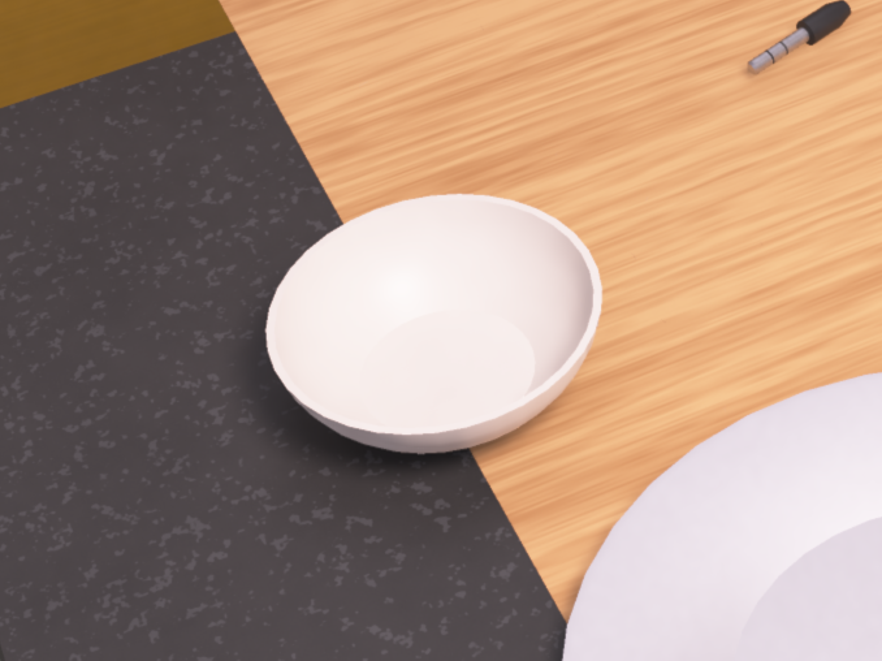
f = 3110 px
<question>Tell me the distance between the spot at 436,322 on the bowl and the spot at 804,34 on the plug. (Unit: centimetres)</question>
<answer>~20.4 centimetres.</answer>
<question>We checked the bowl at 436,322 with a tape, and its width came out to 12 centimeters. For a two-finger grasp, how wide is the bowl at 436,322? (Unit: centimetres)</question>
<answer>12 centimetres.</answer>
